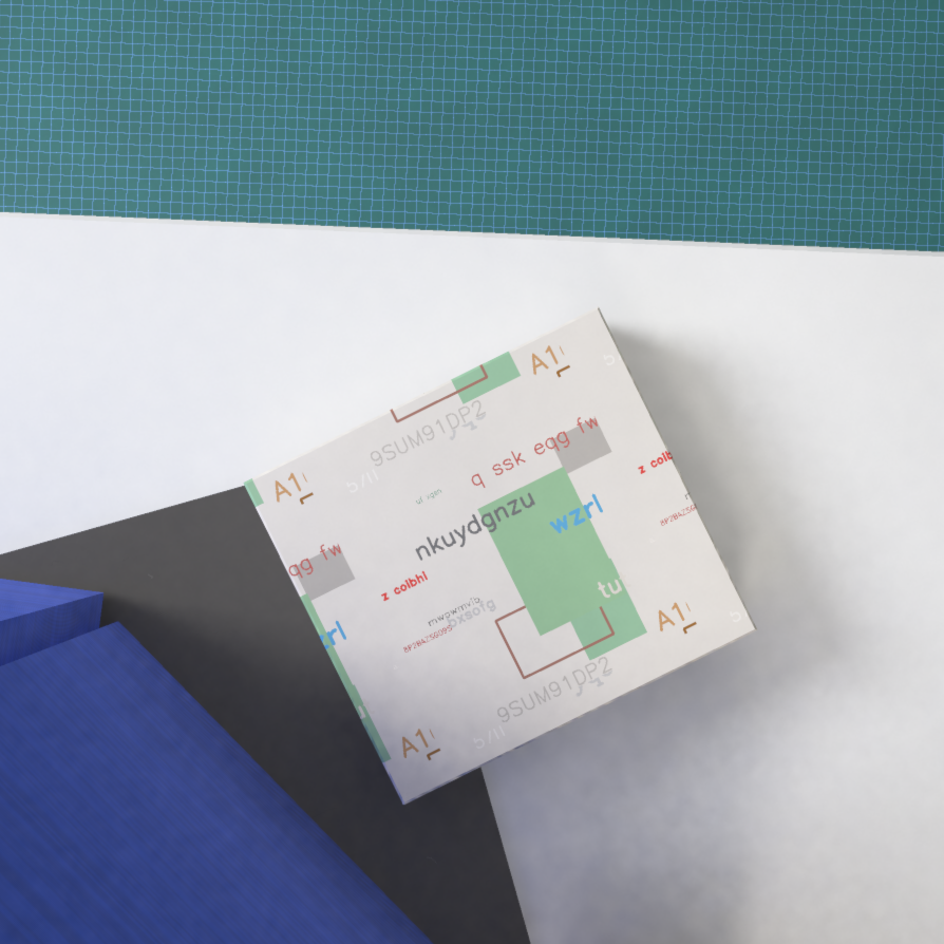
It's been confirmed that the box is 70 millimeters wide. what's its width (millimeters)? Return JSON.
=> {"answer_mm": 70}
